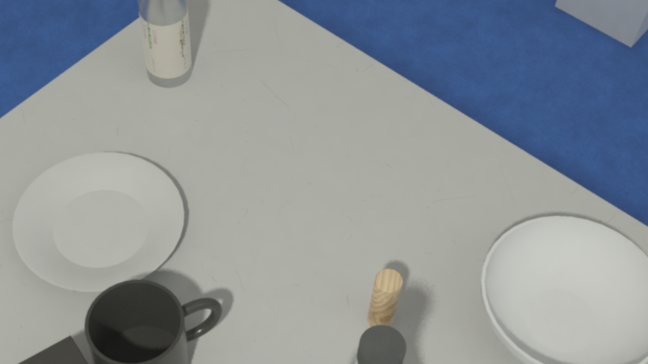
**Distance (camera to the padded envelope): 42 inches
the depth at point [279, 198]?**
37.8 inches.

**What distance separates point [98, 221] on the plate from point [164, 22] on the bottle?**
8.2 inches.

